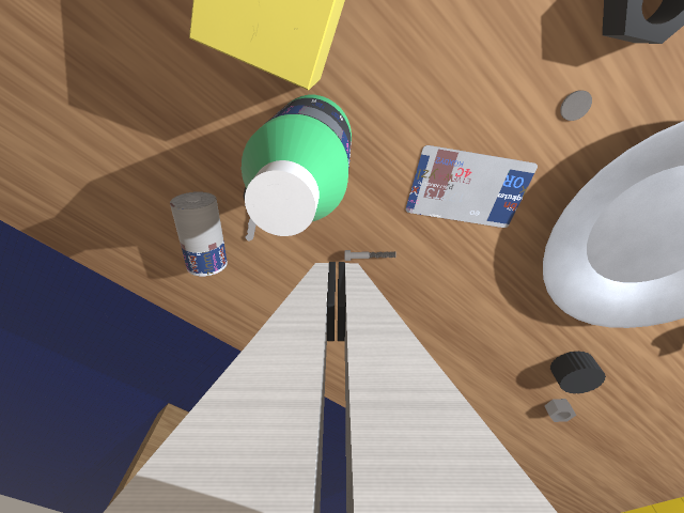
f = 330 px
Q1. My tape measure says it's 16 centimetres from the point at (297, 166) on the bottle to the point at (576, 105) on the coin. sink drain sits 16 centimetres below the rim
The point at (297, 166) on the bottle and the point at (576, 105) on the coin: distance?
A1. 16 centimetres

